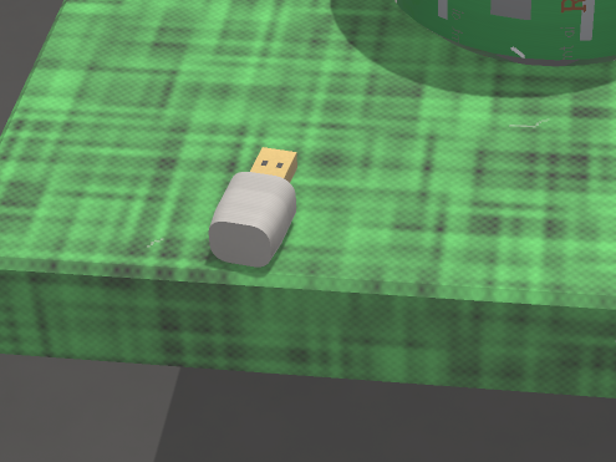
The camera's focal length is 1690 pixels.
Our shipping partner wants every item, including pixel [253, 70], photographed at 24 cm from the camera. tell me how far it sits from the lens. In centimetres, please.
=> 42
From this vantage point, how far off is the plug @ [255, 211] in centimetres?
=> 35.8
